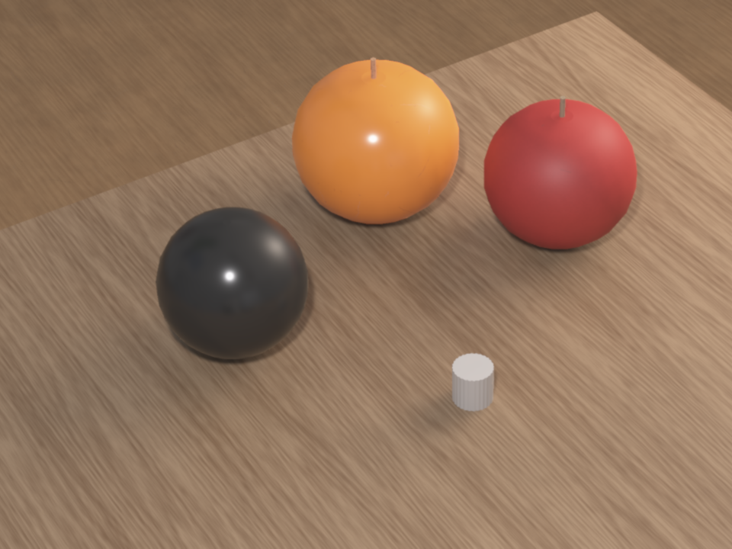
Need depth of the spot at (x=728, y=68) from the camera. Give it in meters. roughly 2.298 m
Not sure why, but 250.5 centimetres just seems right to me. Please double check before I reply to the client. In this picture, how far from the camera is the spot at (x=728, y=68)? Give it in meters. roughly 2.298 m
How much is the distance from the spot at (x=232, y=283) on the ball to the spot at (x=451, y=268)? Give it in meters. roughly 0.132 m
